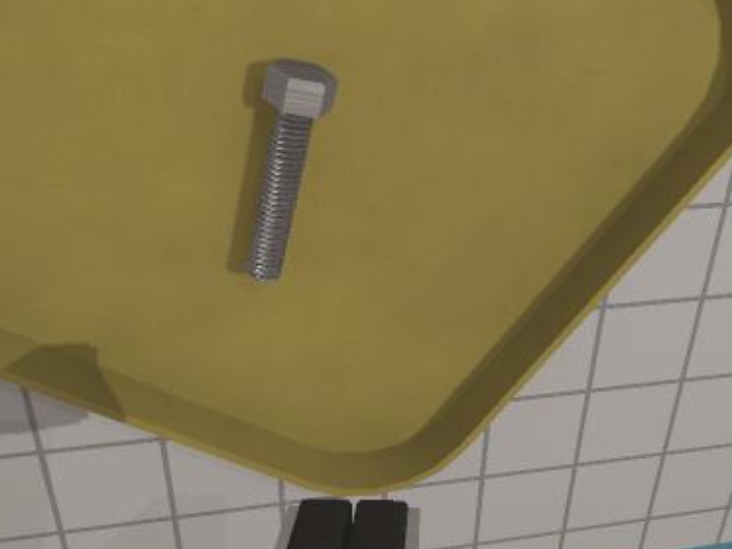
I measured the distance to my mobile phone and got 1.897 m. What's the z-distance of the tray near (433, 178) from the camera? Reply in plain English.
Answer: Looks like 0.264 m.
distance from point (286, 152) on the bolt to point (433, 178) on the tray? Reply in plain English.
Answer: Estimated: 0.046 m.
